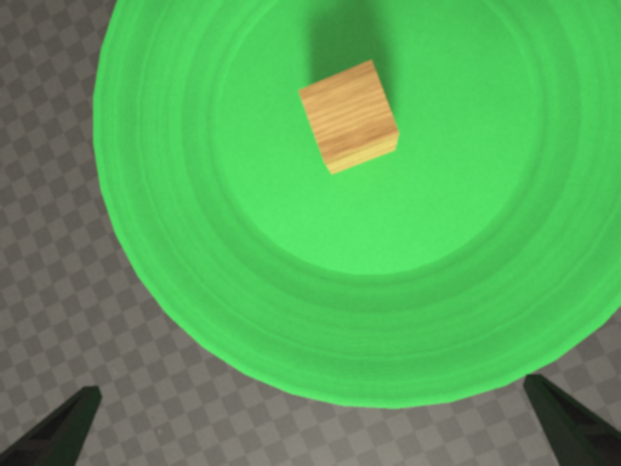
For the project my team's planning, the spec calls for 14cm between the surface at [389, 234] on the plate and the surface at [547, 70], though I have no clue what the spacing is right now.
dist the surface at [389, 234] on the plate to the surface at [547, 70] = 10cm
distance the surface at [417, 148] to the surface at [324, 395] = 12cm
